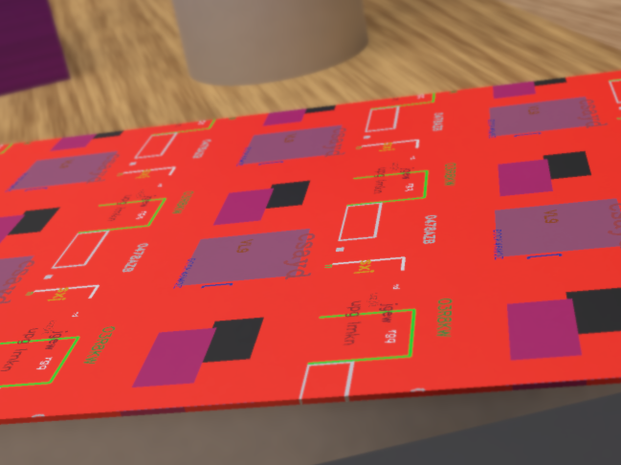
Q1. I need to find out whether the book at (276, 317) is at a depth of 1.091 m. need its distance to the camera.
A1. 0.173 m

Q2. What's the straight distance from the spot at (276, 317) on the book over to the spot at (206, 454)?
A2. 0.027 m

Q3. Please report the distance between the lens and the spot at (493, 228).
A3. 0.189 m

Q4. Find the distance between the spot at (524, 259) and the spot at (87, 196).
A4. 0.109 m

